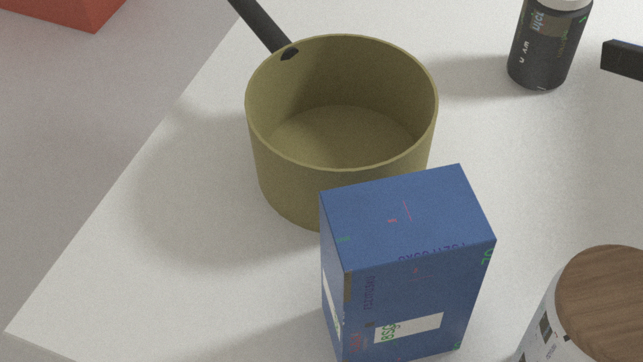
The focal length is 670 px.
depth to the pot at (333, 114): 0.699 meters
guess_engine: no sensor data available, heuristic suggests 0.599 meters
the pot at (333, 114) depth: 0.699 meters
